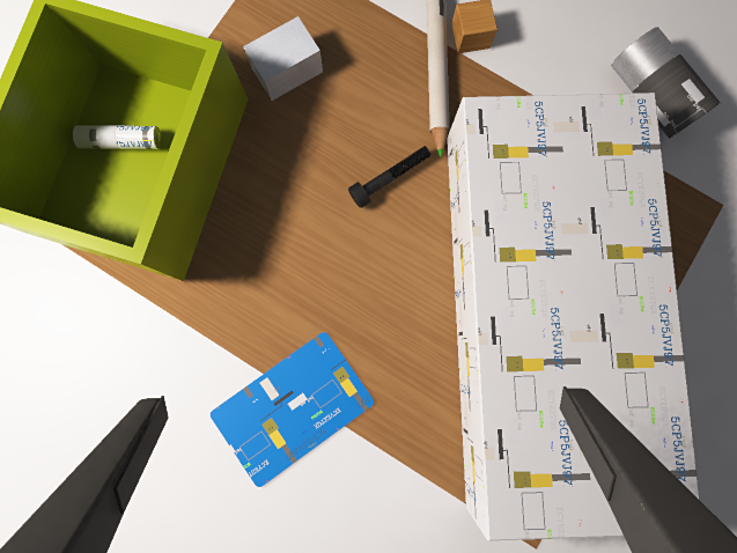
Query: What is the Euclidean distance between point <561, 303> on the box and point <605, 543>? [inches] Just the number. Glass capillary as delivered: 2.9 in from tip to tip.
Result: 6.1
